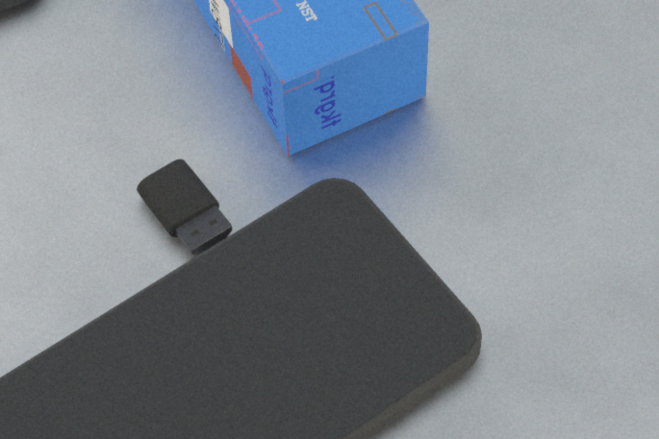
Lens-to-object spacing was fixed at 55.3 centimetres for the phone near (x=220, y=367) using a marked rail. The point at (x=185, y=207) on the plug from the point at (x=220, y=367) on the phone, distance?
Straight line: 6.4 centimetres.

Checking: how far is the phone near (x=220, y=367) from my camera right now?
You said it's 55.3 centimetres.

